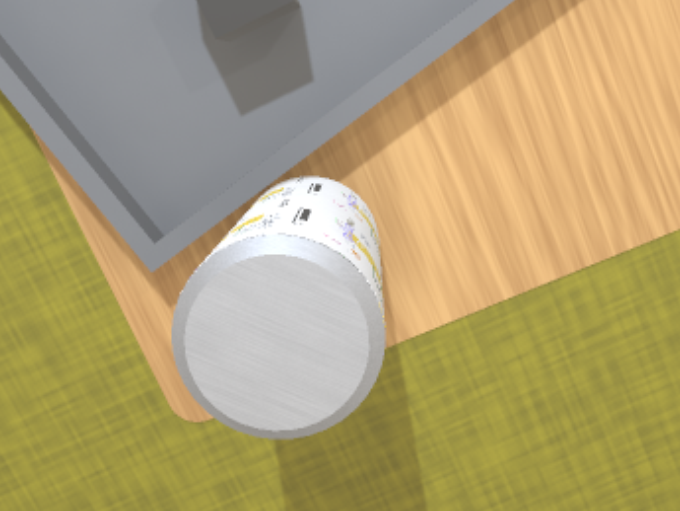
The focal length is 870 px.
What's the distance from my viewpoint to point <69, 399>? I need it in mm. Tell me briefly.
In camera coordinates, point <69, 399> has a depth of 362 millimeters.

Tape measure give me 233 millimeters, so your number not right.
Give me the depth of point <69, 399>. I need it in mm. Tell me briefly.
The z-distance from the camera to point <69, 399> is 233 millimeters.

